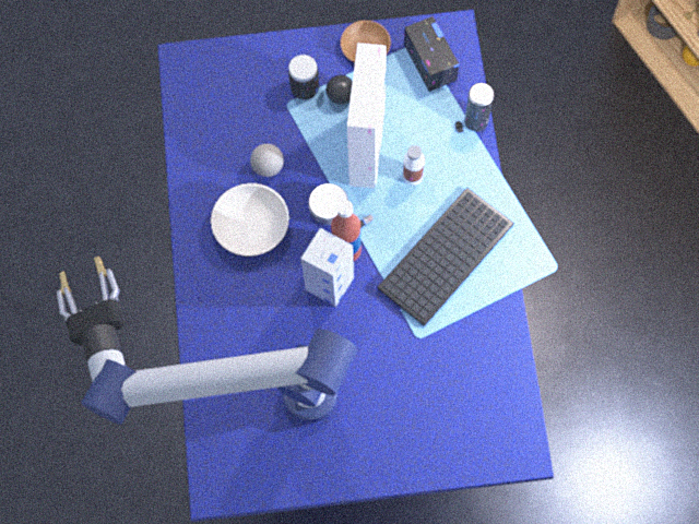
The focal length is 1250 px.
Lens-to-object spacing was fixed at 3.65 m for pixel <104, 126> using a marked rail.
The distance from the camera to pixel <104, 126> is 3.65 m.
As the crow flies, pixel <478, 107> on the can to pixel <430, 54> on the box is 0.19 m.
